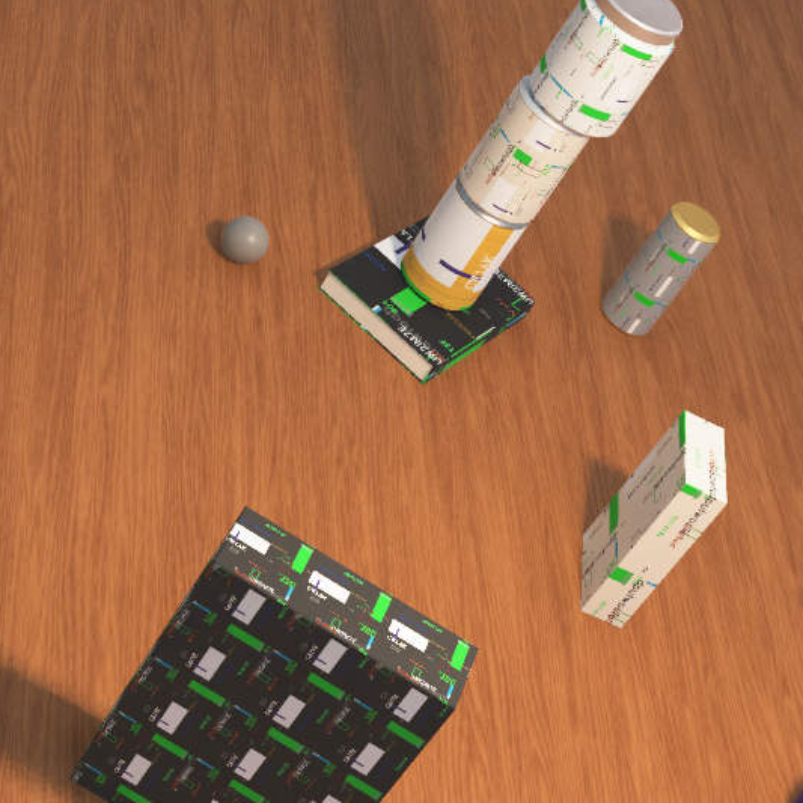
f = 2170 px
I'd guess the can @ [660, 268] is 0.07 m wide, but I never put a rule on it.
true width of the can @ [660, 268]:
0.05 m
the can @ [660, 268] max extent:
0.14 m
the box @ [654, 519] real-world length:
0.18 m
